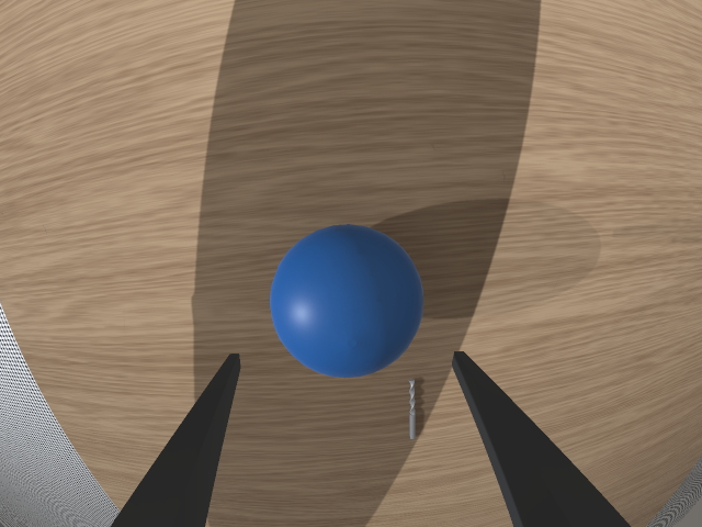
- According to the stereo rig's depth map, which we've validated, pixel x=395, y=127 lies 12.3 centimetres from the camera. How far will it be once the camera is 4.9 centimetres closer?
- 7.4 centimetres
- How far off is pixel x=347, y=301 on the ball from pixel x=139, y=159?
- 9.6 centimetres
